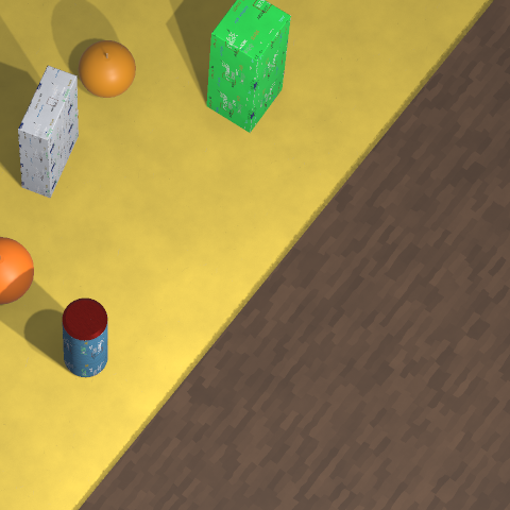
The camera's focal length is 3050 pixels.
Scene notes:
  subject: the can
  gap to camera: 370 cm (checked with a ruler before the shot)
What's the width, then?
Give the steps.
Distance from the camera ≈ 370.0 cm (given)
Opposite edges: (62, 338), (107, 336)
Size in pixels = √((107 − 62)² + (338 − 336)²) = 45 px
Real size = distance from the camera × size in pixels ÷ focal length = 370.0 × 45 ÷ 3050 = 5.5 cm
